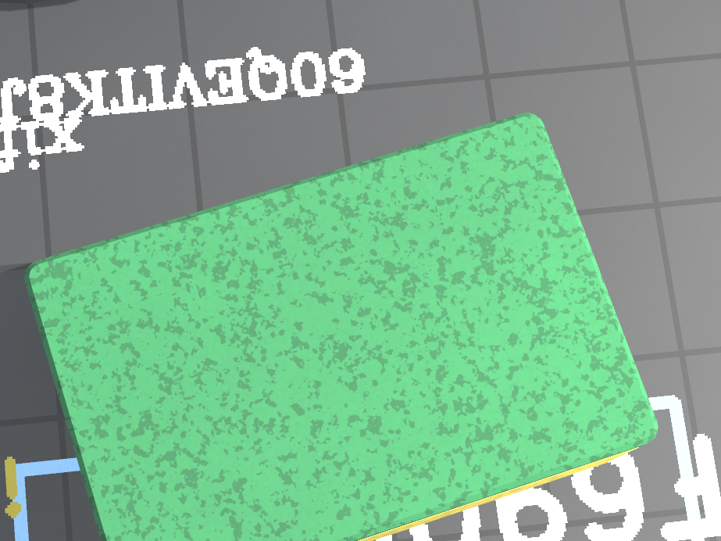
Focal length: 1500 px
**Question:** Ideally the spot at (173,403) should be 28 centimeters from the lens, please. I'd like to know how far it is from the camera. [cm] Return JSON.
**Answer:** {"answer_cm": 25.9}

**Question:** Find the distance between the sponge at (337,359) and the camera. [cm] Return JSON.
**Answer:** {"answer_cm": 26.3}

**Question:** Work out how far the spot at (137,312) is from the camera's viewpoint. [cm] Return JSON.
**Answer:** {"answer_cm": 26.3}

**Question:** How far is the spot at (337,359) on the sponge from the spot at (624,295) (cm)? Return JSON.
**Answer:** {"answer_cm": 7.2}

